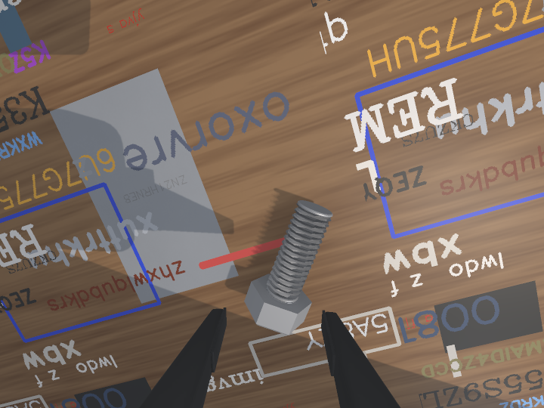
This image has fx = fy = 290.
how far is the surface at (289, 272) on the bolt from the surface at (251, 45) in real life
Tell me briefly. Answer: That's roughly 118 mm.
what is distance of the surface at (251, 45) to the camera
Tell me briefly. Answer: 147 mm, roughly.
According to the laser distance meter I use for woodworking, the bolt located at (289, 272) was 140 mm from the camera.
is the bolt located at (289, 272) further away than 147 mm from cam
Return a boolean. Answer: false
